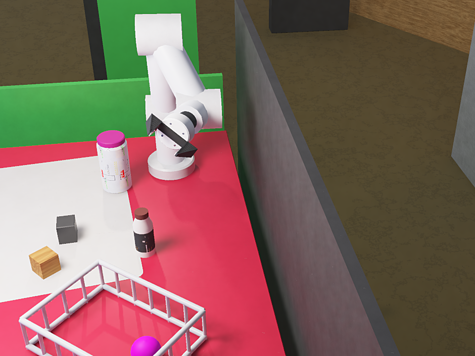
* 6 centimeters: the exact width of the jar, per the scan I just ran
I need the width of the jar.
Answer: 6 centimeters
